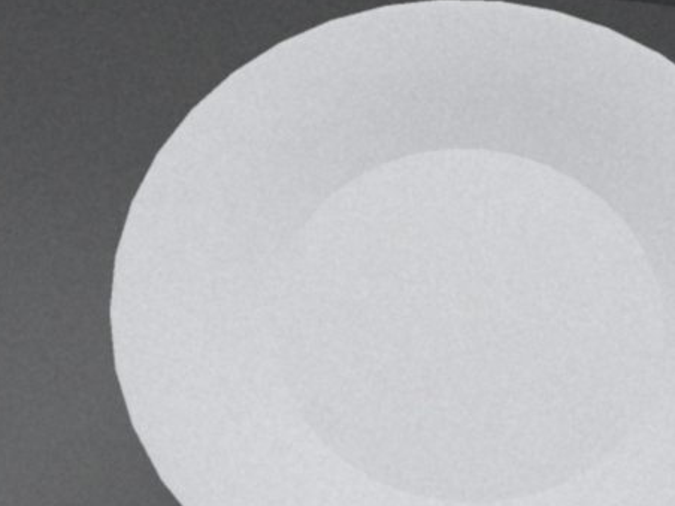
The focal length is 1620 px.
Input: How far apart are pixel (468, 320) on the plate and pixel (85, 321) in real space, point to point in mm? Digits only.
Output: 133
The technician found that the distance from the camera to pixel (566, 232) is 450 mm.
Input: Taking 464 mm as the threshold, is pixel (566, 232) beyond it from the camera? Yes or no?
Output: No.
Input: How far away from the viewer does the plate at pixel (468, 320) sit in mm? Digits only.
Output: 438
